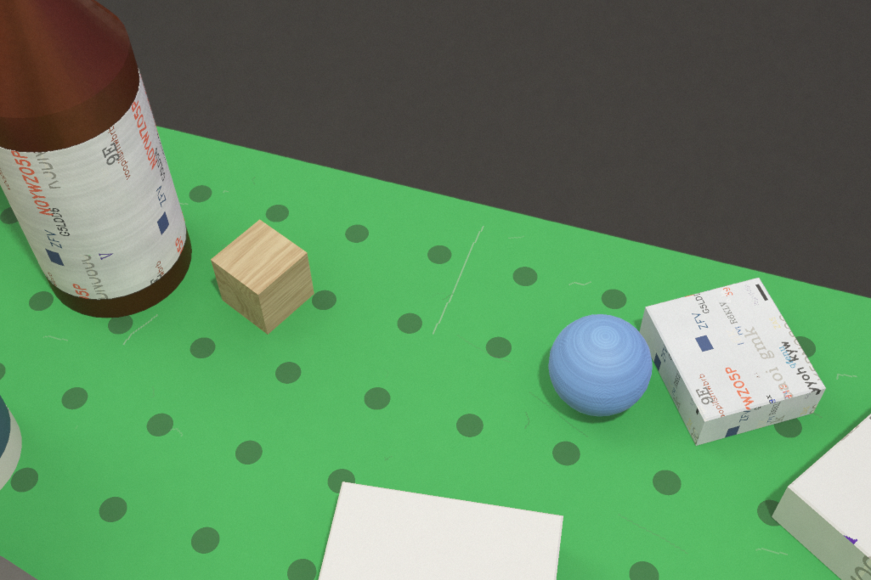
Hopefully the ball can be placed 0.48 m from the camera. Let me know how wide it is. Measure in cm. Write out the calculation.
Distance from the camera ≈ 45.4 cm
Edge pixels: (554, 388), (646, 342)
Size in pixels = √((646 − 554)² + (388 − 342)²) = 103 px
Focal length ≈ 1110 px
Physical size = distance from the camera × size in pixels / focal length = 45.4 × 103 / 1110 = 4.2 cm
